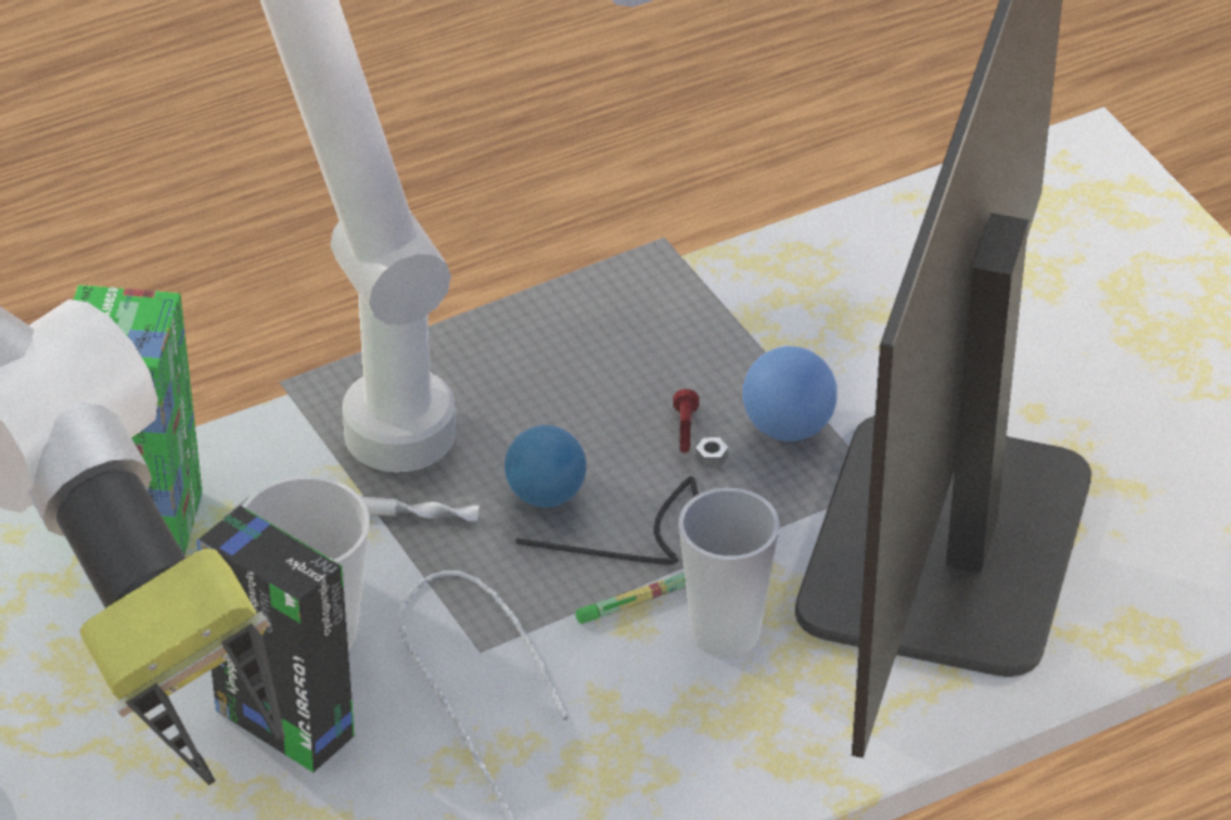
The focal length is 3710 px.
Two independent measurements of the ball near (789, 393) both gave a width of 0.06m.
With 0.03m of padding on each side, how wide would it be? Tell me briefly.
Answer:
It works out to 0.12m.
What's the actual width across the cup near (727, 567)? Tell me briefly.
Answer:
0.05m
